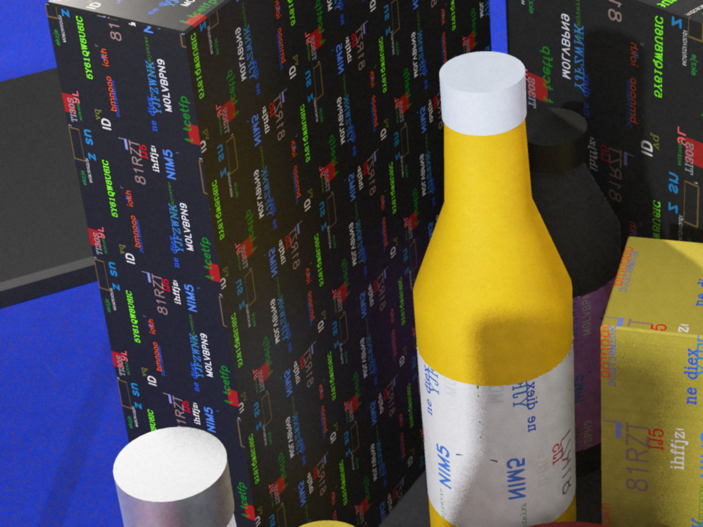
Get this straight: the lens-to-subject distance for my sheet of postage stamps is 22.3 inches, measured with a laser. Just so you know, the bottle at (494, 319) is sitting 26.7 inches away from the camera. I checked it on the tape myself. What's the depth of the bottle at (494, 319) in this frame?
Based on your figure, 26.7 inches.
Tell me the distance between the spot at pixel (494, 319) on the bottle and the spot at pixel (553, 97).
6.1 inches
